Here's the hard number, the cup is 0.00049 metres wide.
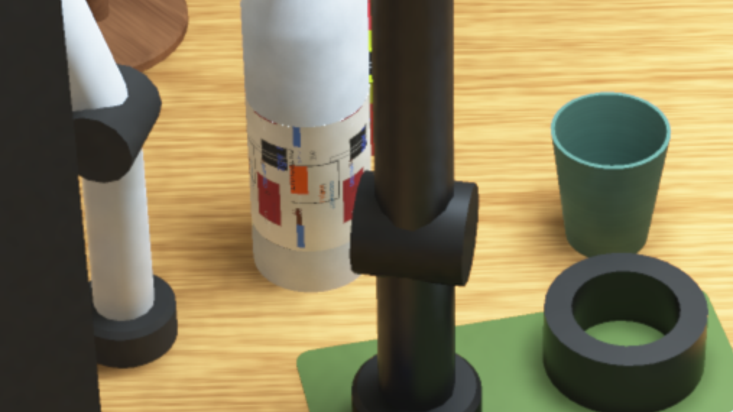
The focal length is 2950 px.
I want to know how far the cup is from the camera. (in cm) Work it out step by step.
0.00049 metres can't be right, so I'll go by the picture.
True size ~ 7.5 cm
Opposite edges: (557, 174), (661, 174)
Size in the image = 661 - 557 = 104 px
Depth = focal length * true size / size in the image = 2950 * 7.5 / 104 = 212.7 cm
